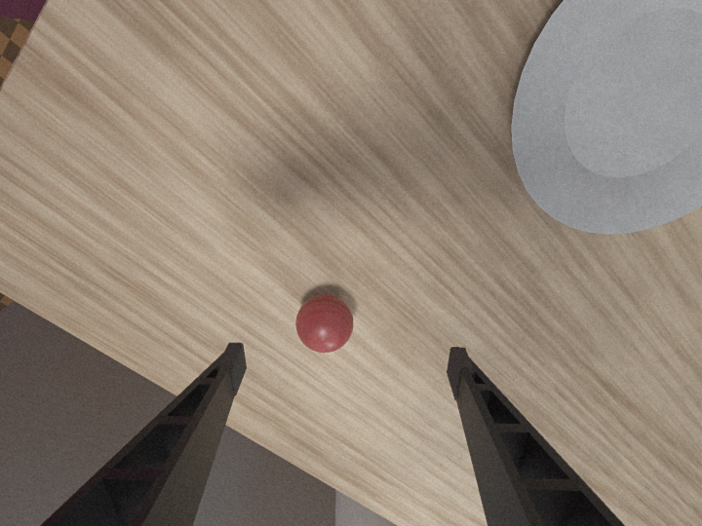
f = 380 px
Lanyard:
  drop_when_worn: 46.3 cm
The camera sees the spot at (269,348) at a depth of 31.6 cm.
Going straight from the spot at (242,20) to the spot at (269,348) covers 23.3 cm.
